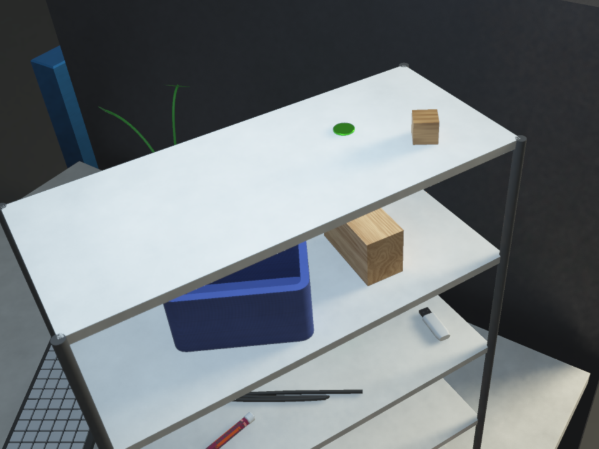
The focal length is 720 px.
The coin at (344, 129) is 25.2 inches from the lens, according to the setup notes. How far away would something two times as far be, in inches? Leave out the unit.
50.4
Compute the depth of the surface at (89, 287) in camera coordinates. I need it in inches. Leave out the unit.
20
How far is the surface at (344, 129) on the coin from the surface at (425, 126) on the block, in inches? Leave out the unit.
3
